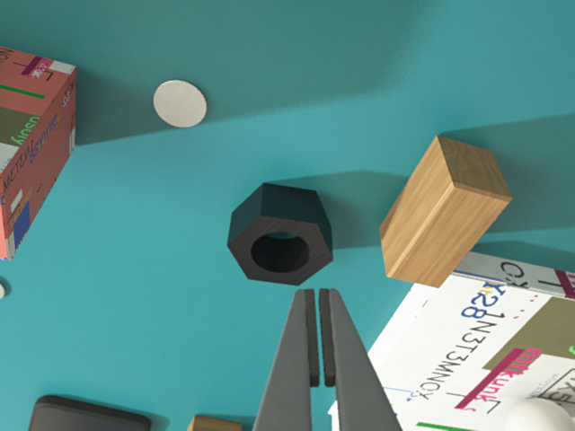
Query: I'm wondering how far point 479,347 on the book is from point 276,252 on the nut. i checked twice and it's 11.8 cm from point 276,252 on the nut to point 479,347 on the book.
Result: 11.8 cm
